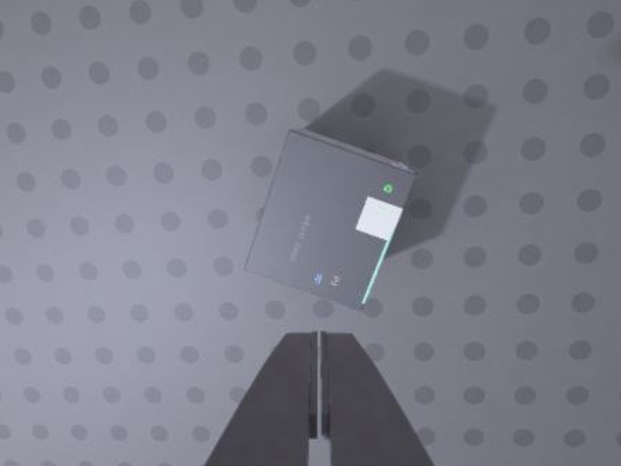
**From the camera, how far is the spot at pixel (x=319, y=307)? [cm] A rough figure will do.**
~30 cm

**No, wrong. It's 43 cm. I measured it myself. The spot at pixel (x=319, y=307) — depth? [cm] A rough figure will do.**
43 cm

